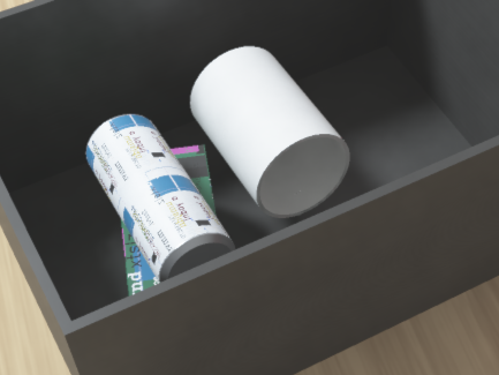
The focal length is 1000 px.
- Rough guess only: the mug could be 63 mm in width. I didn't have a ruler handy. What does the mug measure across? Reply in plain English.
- The width of the mug is 75 mm.
